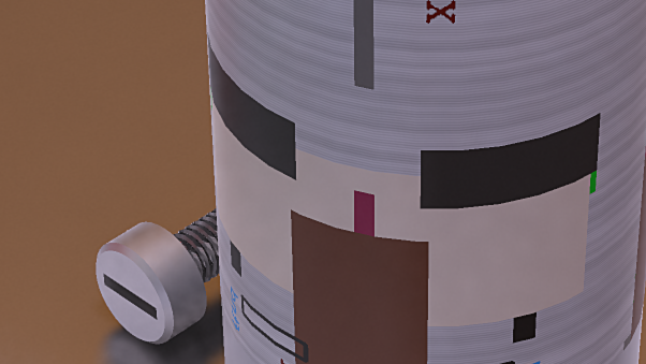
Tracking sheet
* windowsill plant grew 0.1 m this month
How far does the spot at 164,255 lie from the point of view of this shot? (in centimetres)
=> 50.1
